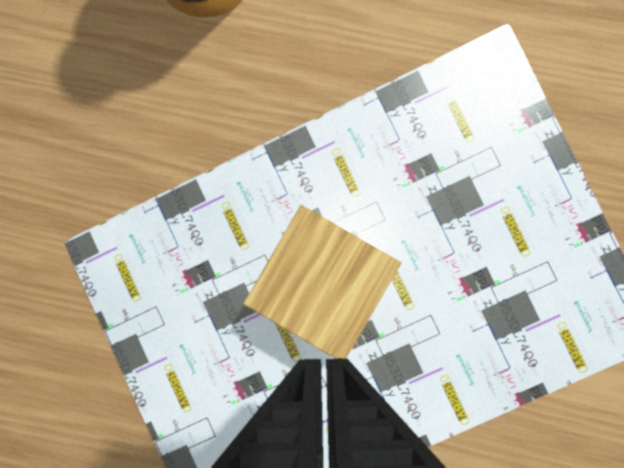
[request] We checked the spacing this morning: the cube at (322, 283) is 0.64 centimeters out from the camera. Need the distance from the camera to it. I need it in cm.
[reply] Roughly 18 centimeters. The 0.64 centimeters figure must have the wrong number or unit.
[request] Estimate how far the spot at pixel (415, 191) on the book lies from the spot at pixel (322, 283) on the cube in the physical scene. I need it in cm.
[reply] 6 centimeters
